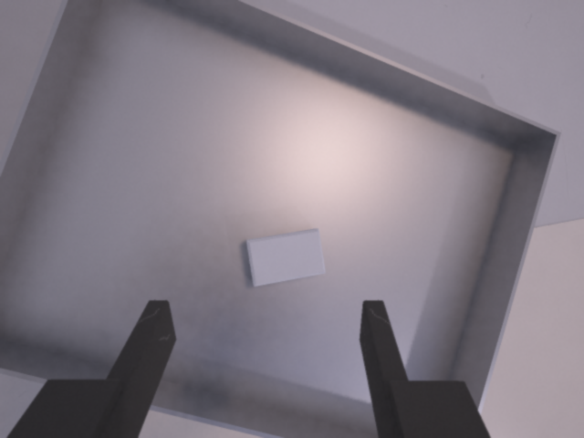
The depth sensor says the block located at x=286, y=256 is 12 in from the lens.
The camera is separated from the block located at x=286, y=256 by 12 in.
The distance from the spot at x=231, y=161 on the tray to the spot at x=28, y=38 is 7.3 in.
